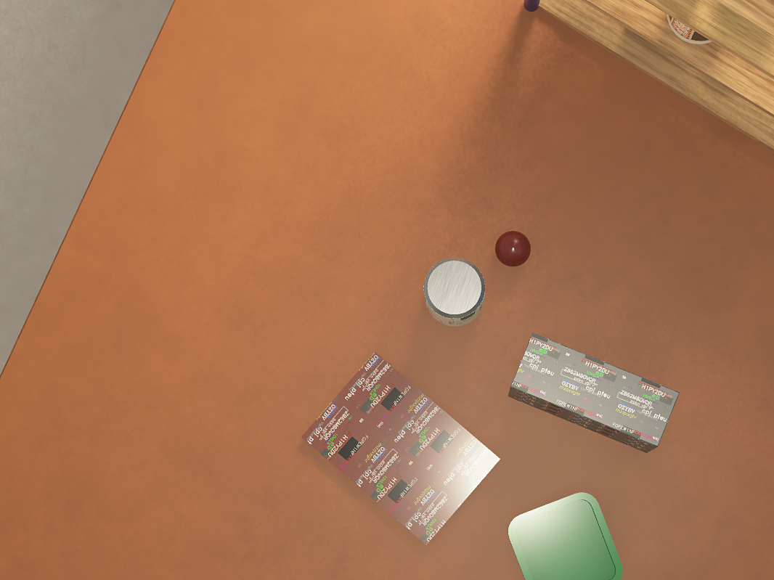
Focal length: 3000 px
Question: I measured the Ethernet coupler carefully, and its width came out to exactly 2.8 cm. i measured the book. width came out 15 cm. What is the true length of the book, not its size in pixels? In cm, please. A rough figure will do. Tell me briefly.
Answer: 22 cm end to end.

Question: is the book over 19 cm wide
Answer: no

